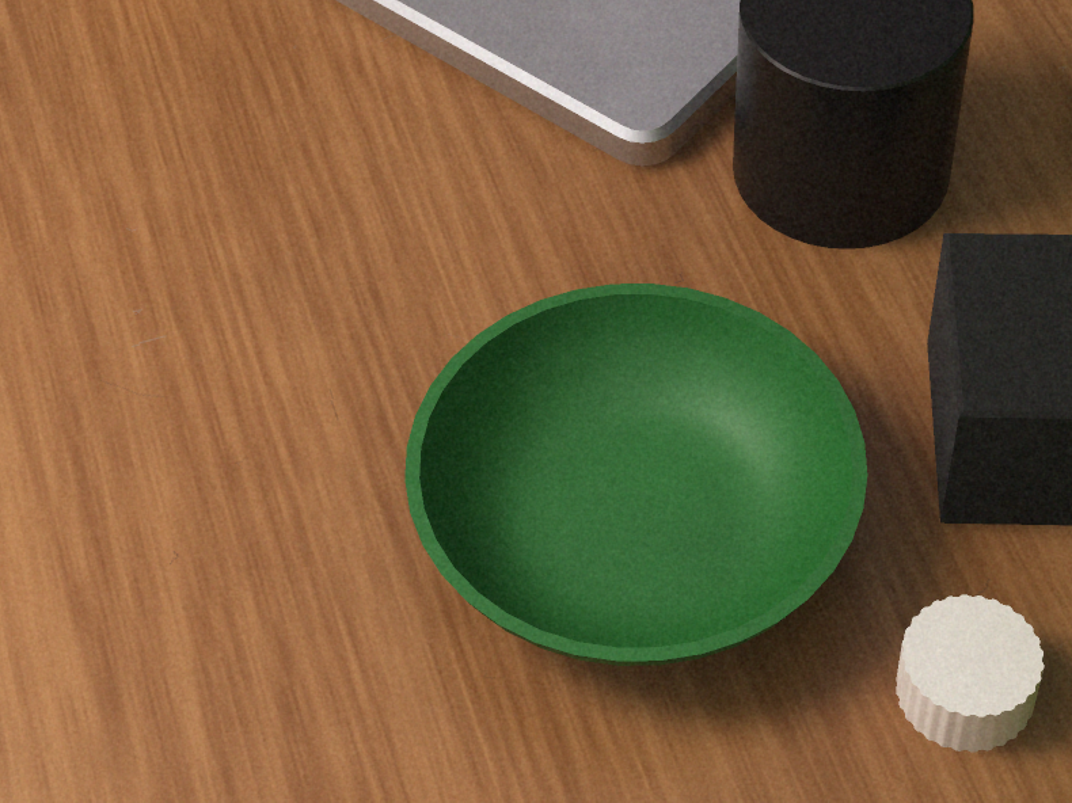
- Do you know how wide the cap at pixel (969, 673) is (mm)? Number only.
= 27
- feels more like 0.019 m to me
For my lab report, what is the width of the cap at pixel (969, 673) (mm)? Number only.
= 27
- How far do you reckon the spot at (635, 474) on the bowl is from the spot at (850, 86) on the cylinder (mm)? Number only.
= 95
